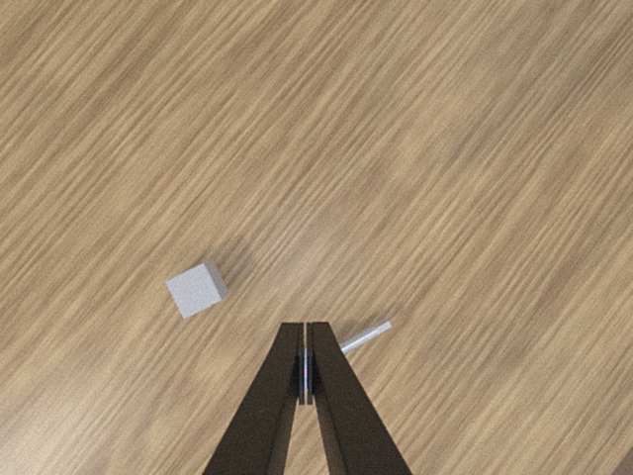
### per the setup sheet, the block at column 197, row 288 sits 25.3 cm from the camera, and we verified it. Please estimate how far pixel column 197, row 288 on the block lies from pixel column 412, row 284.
approximately 17.2 cm

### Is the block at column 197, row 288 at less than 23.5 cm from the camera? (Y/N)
N

